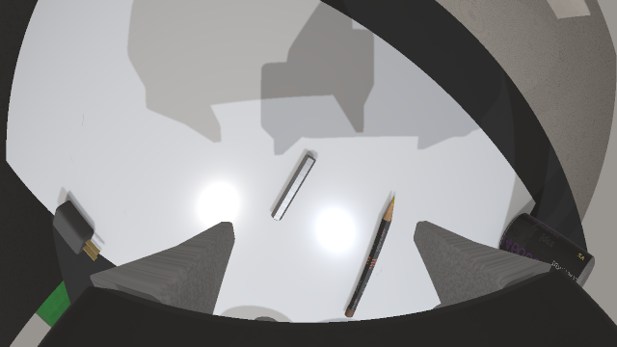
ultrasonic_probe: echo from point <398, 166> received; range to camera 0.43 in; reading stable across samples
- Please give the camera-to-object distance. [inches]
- I think there's been a mix-up: it looks like 6.4 in, not 0.43 in.
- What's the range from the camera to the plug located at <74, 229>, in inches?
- ~5.2 in
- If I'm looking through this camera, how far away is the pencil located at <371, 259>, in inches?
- ~7 in
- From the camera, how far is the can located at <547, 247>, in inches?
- ~5.4 in
